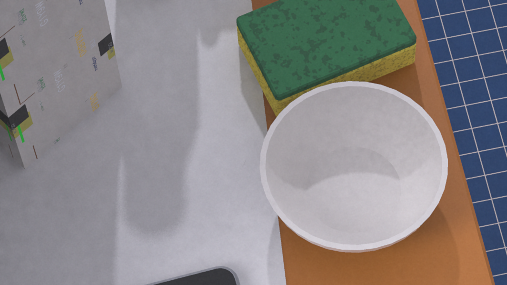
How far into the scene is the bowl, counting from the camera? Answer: about 1.07 metres
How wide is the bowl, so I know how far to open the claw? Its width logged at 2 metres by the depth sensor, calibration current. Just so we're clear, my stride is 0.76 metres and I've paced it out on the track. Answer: I think there's been a mix-up: it looks like 0.099 metres, not 2 metres.
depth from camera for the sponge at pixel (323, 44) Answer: about 1.075 metres
